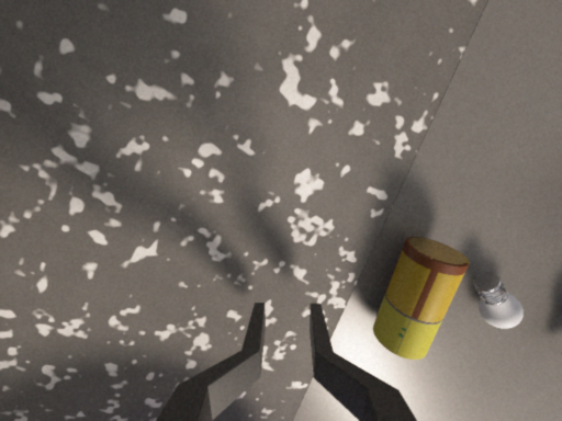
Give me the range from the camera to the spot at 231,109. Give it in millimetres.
approximately 104 millimetres
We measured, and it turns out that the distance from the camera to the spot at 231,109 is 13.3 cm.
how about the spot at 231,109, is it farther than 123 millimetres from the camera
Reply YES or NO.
YES
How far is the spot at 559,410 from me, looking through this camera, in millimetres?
approximately 296 millimetres
